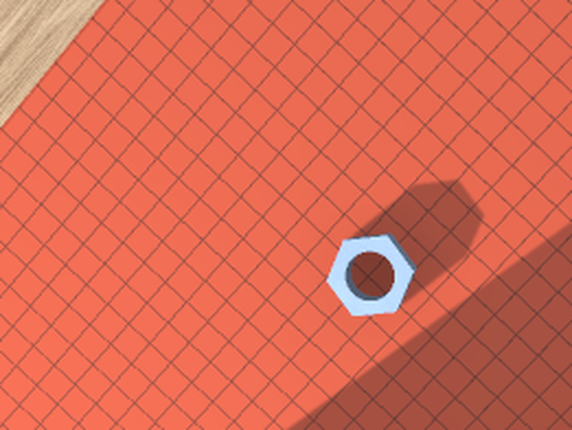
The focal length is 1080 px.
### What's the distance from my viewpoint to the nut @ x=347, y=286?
14.2 in

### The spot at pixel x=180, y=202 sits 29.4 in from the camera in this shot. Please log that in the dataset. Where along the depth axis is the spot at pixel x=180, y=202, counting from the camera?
29.4 in

